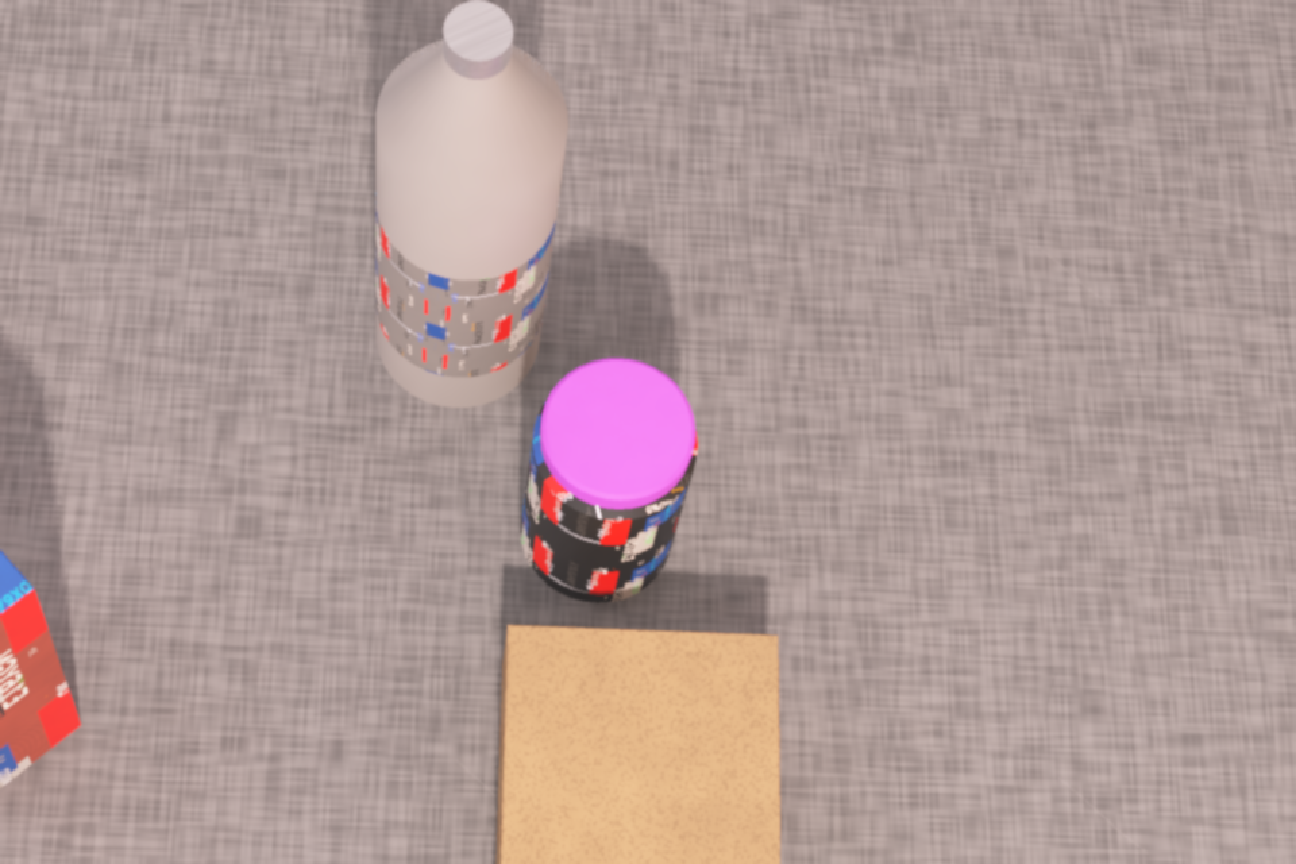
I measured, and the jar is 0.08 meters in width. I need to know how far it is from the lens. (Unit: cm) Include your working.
Actual size ≈ 8.0 cm (from the question)
Endpoints: (530, 461), (684, 499)
Size in the image = √((684 - 530)² + (499 - 461)²) = 159 px
Focal length ≈ 2730 px
Depth = focal length × actual size / size in the image = 2730 × 8.0 / 159 = 137.4 cm
